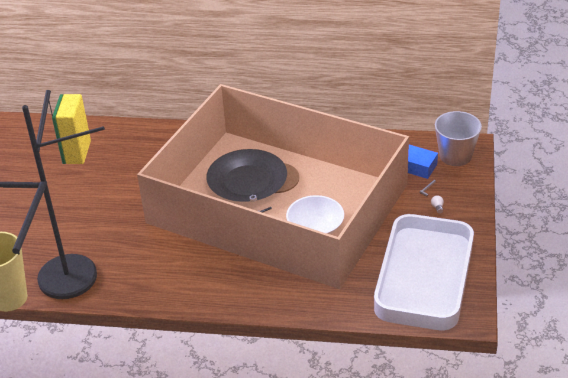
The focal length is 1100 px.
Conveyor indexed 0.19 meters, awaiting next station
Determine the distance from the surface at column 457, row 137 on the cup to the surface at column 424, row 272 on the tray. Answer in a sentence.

My estimate is 0.36 meters.

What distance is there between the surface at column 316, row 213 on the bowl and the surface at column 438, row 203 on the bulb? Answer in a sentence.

That's roughly 0.22 meters.

